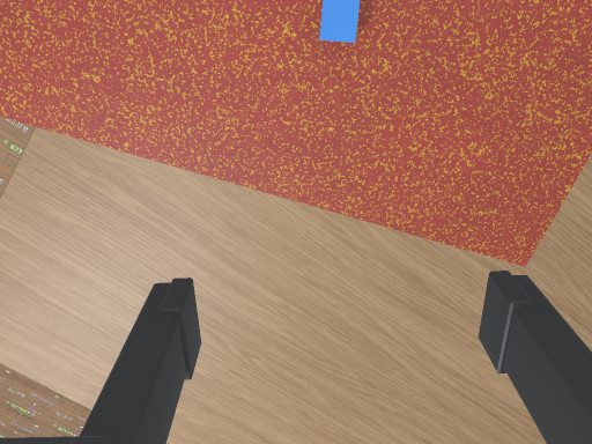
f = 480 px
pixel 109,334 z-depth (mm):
529
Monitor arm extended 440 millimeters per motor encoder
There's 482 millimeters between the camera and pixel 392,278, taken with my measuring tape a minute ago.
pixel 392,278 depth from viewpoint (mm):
482
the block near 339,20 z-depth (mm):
364
